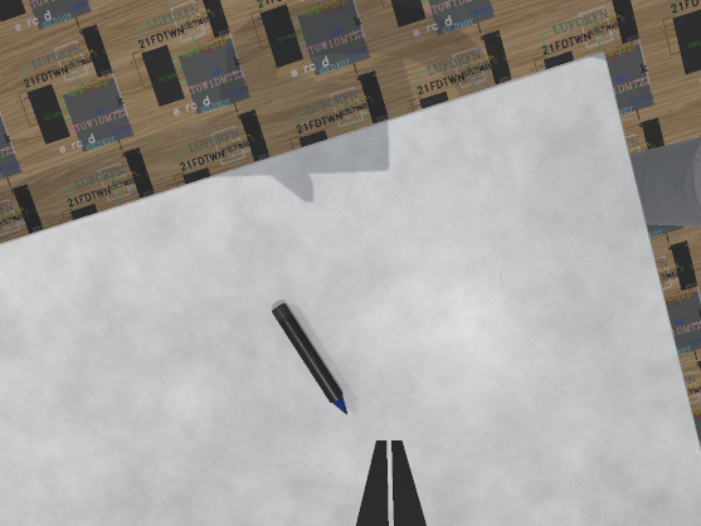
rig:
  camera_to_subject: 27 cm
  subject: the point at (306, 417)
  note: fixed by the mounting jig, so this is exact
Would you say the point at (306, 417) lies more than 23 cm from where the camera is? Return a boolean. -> True
